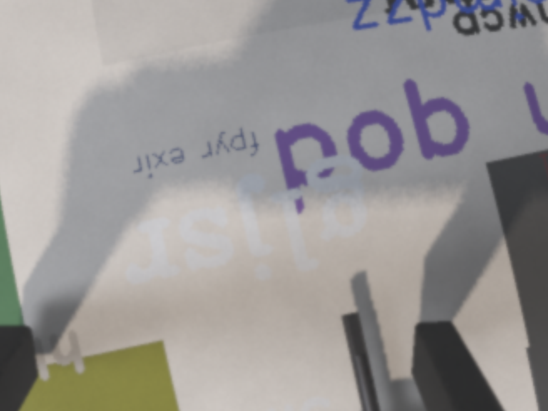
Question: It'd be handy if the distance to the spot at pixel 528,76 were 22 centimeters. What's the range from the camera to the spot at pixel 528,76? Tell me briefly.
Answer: Estimated at 19 centimeters.

